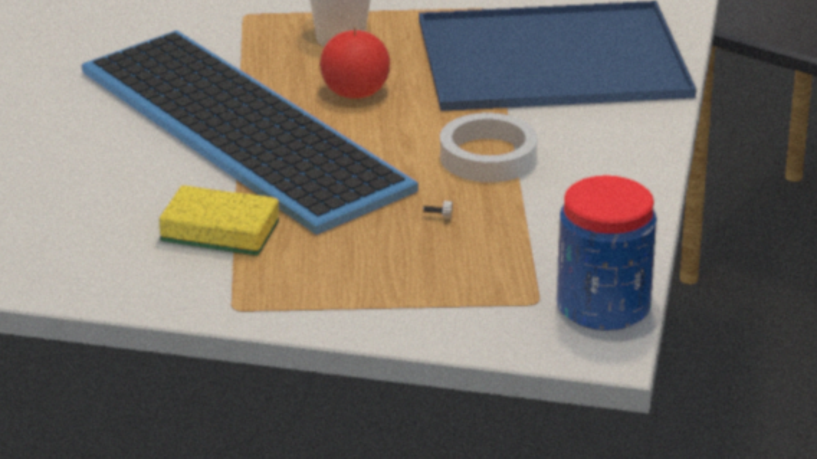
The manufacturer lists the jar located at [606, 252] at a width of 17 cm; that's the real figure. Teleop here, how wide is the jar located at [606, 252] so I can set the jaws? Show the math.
Actual size = 17.0 cm (from the question)
So the width is 17.0 cm.
